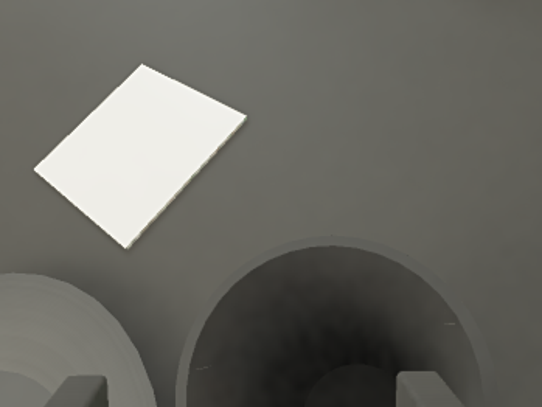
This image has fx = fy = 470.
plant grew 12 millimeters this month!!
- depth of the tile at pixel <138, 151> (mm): 296
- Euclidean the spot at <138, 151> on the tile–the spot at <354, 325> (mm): 189
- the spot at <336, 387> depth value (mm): 194
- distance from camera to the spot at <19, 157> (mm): 327
